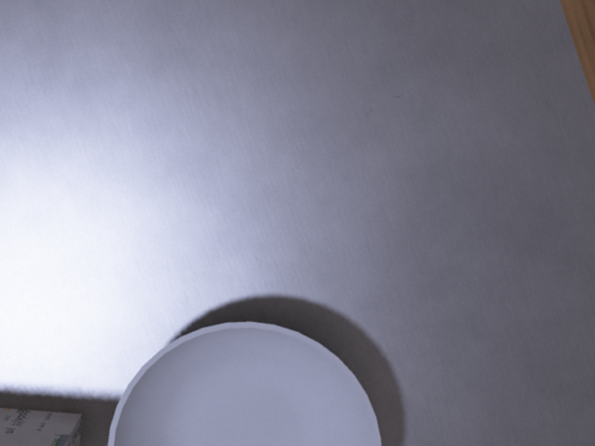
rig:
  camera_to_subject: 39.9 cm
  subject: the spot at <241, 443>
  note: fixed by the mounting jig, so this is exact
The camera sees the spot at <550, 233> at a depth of 39.9 cm.
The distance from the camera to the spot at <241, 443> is 39.9 cm.
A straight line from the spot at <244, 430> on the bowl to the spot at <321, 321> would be 5.6 cm long.
